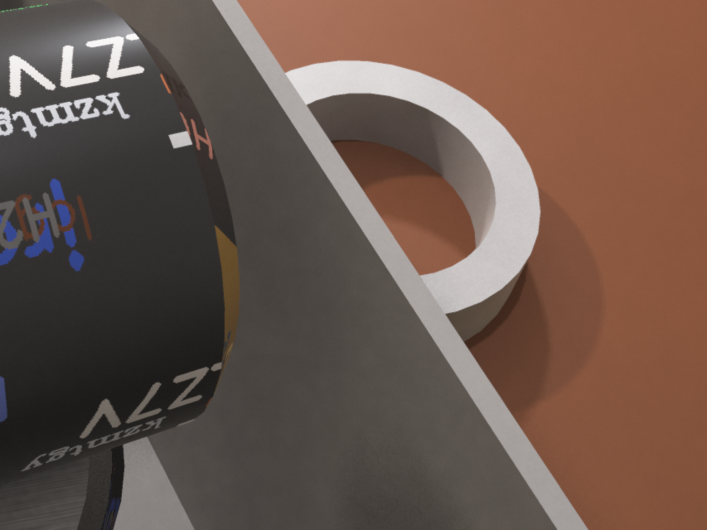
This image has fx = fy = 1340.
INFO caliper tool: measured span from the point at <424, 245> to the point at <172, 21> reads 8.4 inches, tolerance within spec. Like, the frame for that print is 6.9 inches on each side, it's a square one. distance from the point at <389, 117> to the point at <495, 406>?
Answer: ~11.4 inches.
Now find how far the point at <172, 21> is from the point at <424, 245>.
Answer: 8.4 inches.
